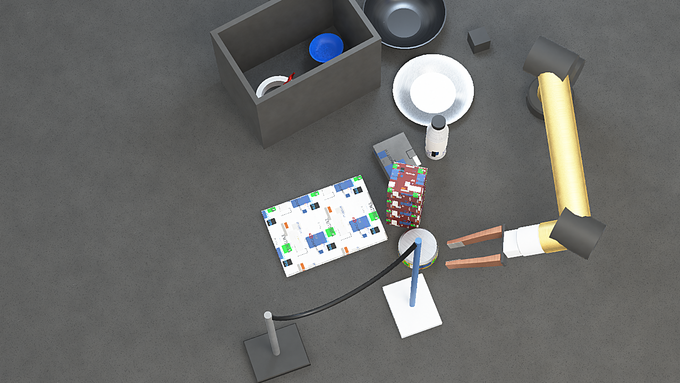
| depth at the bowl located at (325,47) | 9.7 feet. |
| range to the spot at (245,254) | 9.3 feet. |
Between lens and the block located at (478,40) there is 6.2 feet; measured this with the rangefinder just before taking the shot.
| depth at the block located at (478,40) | 6.2 feet. |
